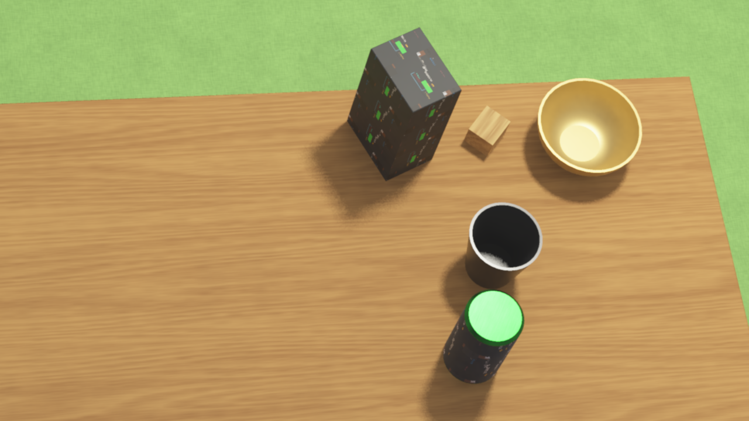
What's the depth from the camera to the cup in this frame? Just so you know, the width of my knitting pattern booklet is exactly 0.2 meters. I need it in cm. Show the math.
True size: about 10.0 cm
Edges: (467, 274), (529, 213)
Size in pixels = sqrt((529 - 467)^2 + (274 - 213)^2) = 87 px
Focal length: about 1930 px
Depth = focal length * true size / size in pixels = 1930 * 10.0 / 87 = 221.8 cm
